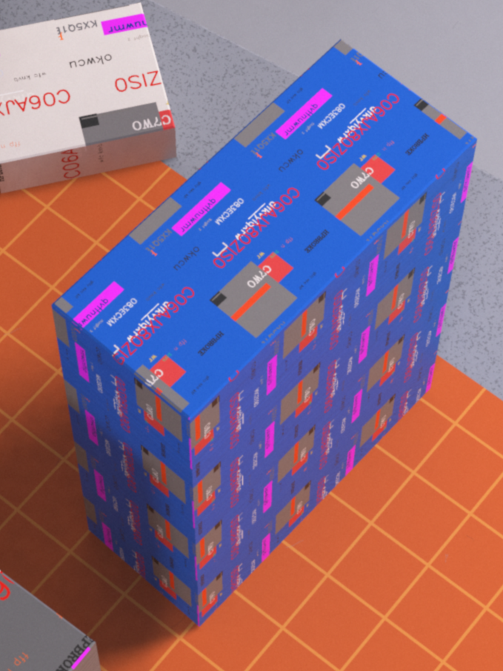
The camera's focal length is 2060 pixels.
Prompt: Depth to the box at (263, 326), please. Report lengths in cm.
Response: Around 72 cm

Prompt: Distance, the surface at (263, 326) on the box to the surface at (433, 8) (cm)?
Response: Around 143 cm

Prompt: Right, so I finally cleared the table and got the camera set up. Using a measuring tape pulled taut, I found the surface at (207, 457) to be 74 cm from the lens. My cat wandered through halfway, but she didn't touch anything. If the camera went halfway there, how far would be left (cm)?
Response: 37 cm

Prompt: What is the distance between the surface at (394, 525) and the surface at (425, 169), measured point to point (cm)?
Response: Around 22 cm

